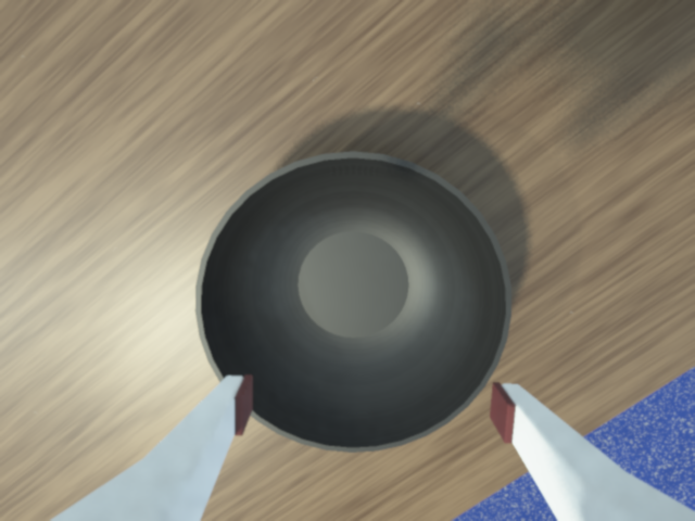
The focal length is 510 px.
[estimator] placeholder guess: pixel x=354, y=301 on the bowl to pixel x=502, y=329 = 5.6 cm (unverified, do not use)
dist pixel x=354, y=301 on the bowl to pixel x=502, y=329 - 9.3 cm.
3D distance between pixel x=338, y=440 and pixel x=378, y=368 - 5.2 cm.
